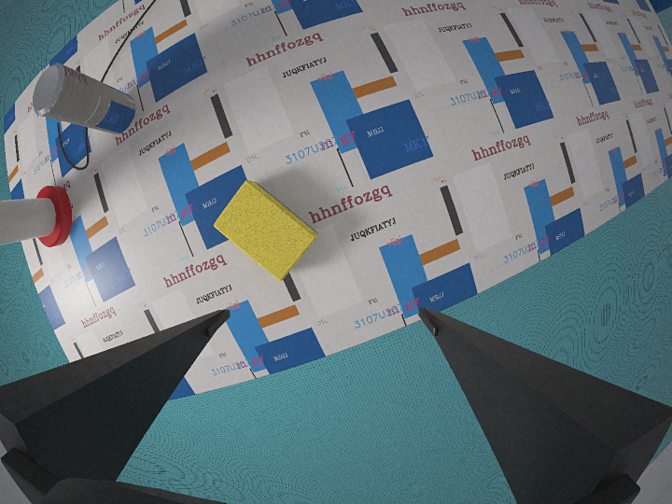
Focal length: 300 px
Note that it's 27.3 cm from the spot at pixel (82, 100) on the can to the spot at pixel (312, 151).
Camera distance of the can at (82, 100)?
Approx. 20.3 cm

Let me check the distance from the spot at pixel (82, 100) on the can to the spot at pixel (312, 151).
27.3 cm

